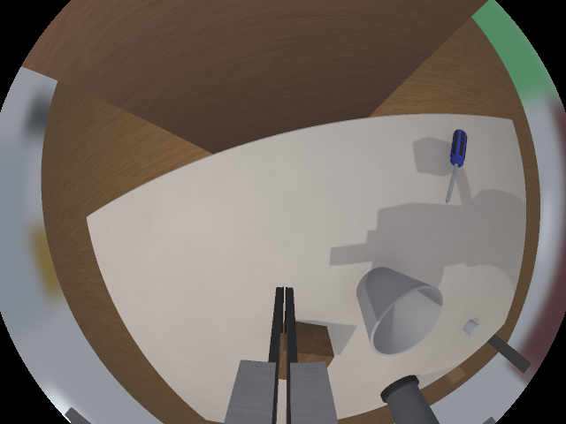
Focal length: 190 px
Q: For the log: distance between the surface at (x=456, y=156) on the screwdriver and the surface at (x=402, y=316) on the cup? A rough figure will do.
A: ~22 centimetres
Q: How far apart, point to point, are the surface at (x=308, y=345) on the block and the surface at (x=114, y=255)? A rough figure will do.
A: ~32 centimetres
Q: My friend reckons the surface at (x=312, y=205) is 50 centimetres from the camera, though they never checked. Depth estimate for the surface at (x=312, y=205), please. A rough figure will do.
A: ~20 centimetres
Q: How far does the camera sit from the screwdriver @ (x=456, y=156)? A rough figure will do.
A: ~16 centimetres
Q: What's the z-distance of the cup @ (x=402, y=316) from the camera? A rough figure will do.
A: ~16 centimetres
